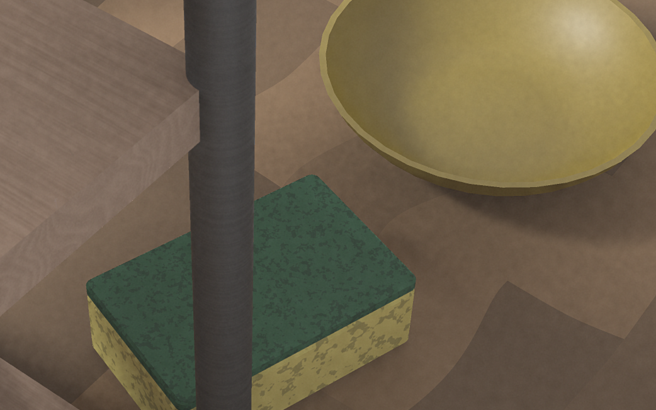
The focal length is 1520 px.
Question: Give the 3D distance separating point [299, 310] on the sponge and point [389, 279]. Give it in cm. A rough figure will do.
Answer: roughly 4 cm

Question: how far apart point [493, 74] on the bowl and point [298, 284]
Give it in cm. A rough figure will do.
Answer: roughly 19 cm

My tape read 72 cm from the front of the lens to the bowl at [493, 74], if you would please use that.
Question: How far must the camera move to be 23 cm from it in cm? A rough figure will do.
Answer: 49 cm

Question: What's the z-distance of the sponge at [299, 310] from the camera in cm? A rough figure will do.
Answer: roughly 57 cm

